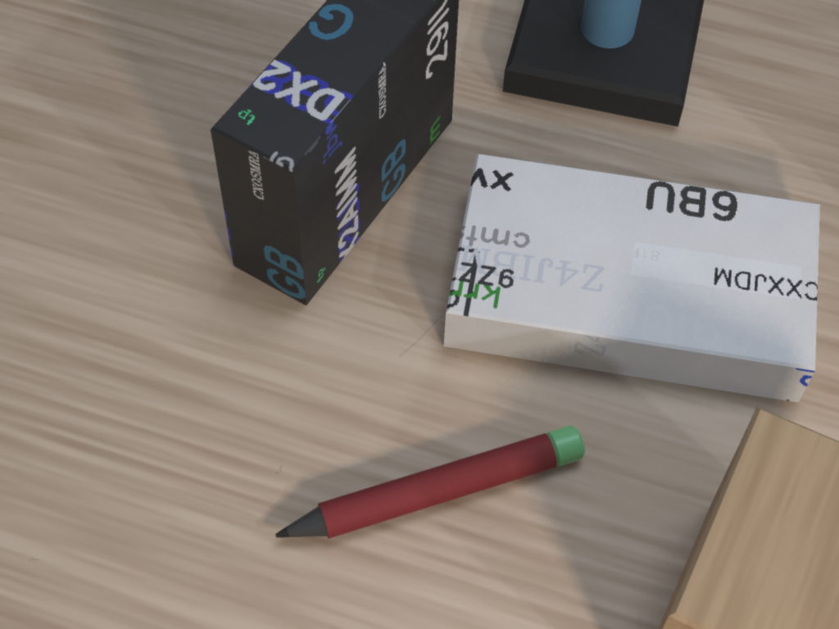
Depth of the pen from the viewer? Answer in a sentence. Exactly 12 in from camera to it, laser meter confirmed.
That's 12 in.
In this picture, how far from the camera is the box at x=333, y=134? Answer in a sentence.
That's 11.8 in.
